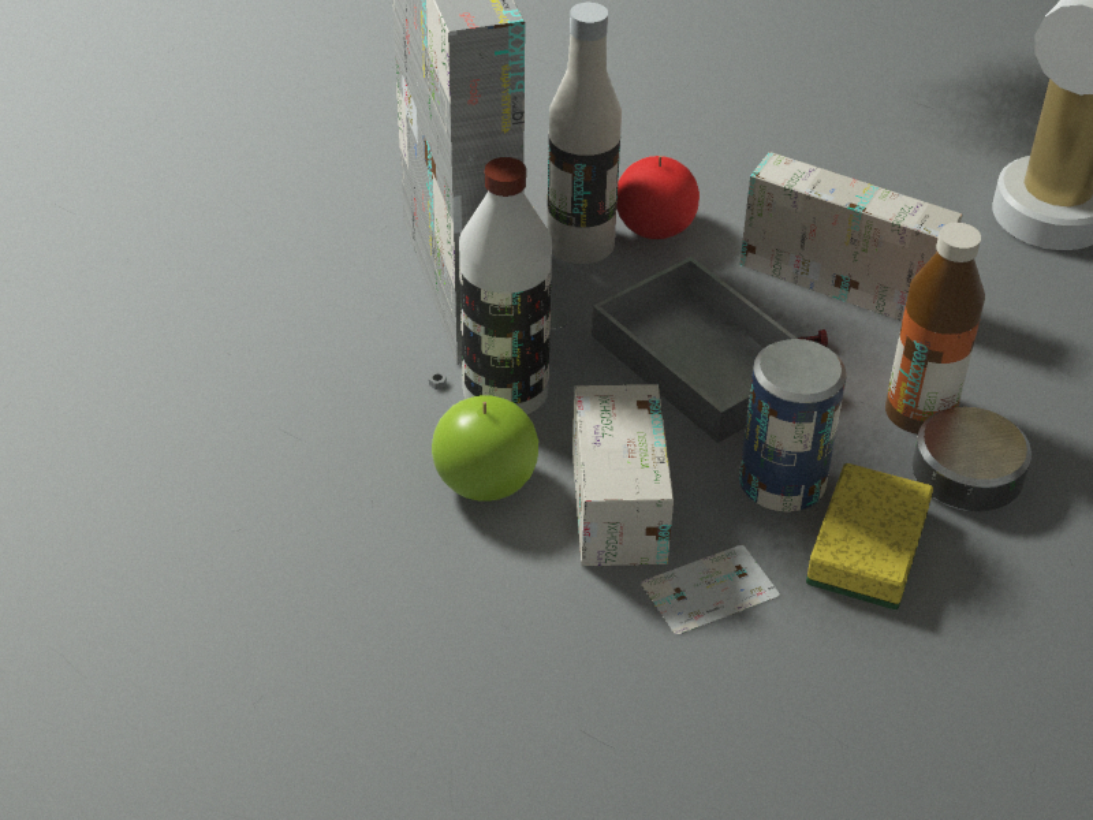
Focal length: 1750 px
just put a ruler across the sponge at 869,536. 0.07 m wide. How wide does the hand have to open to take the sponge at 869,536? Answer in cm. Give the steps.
True size ≈ 7.0 cm (given)
So the width is 7.0 cm.
